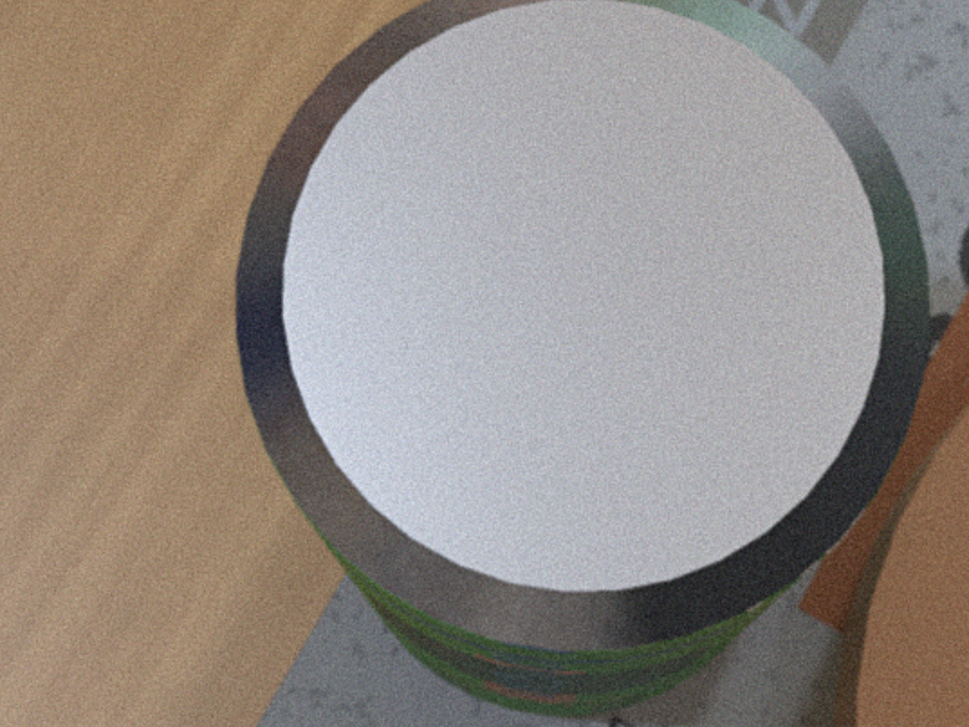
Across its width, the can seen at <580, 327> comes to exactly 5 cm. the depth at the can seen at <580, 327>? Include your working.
True size = 5.0 cm (as stated)
Edge pixels: (318, 533), (849, 91)
Apparent size = √((849 − 318)² + (533 − 91)²) = 691 px
Focal length ≈ 2760 px
Depth = focal length × true size ÷ apparent size = 2760 × 5.0 ÷ 691 = 20.0 cm
